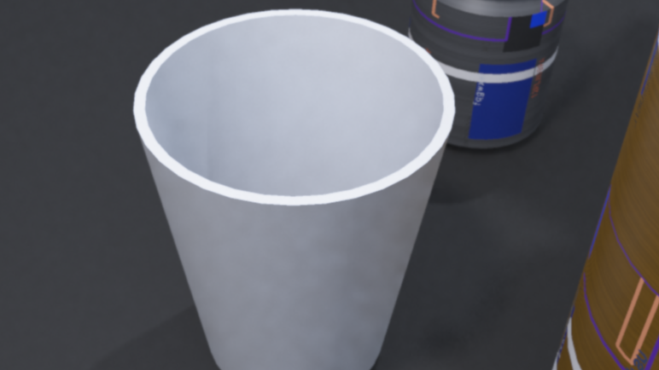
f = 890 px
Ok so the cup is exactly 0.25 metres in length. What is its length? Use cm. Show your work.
Actual span = 25.0 cm, as given
Answer: 25.0 cm
